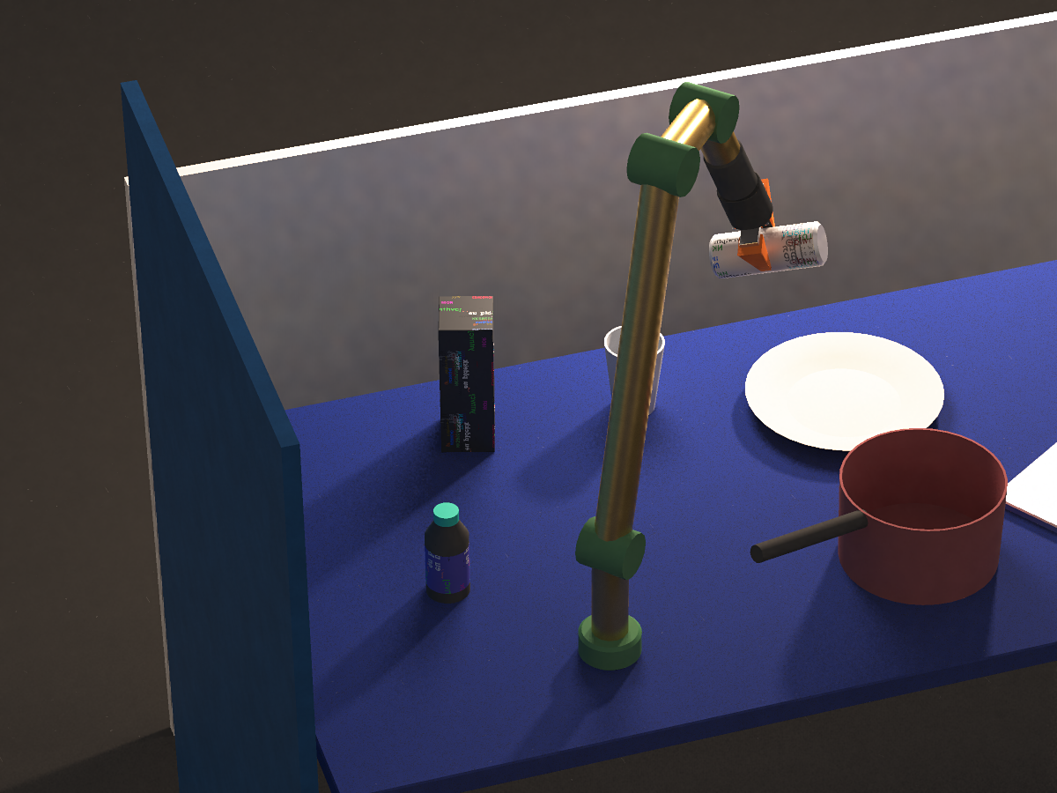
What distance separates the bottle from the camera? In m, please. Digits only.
4.54
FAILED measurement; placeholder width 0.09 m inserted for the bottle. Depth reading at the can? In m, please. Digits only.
4.55
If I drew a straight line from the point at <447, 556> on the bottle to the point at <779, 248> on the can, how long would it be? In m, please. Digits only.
0.54
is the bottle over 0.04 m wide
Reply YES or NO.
YES
